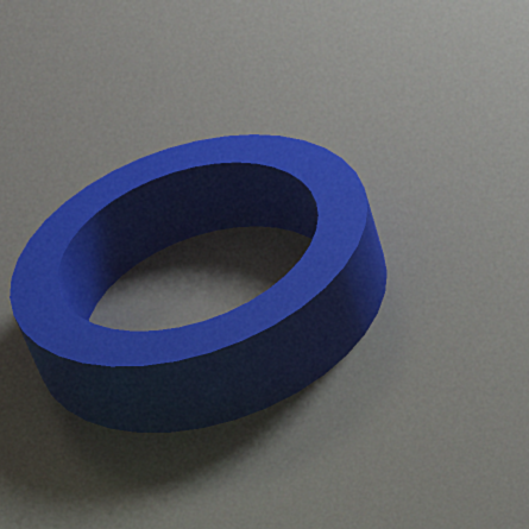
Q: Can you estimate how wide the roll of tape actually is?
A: About 100mm
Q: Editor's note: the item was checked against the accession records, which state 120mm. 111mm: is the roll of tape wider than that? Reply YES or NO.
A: YES
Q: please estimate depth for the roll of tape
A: About 596mm
